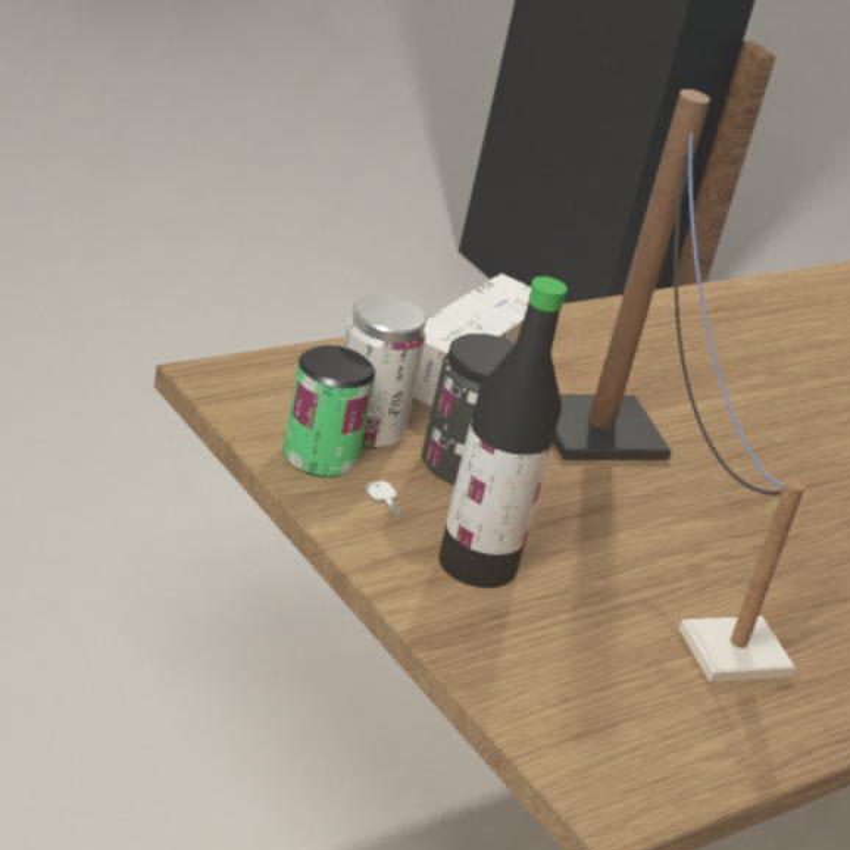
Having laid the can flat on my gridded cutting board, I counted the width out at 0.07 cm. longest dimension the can 0.13 m.
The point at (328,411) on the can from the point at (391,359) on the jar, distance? 0.09 m.
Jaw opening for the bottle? 0.07 m.
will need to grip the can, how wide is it 0.07 cm can't be right. It looks like about 0.07 m.
